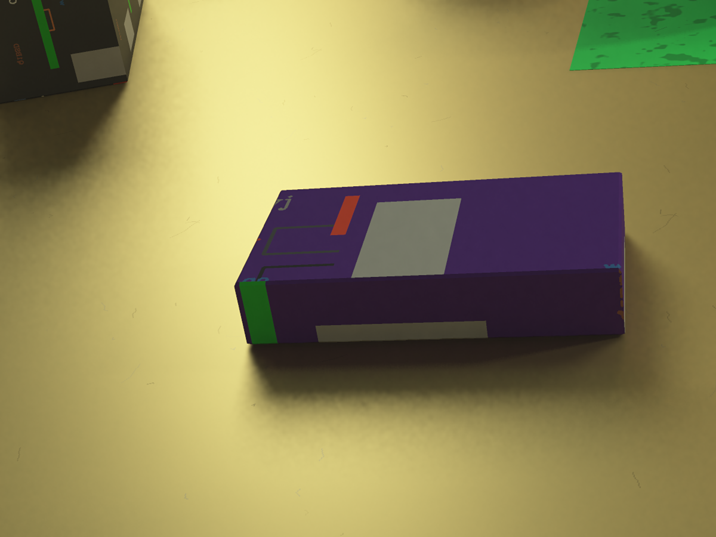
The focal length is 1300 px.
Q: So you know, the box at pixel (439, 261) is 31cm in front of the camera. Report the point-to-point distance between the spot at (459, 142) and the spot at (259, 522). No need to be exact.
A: around 18cm
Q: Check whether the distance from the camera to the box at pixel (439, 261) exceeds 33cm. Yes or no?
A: no
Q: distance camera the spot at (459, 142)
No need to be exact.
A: around 41cm
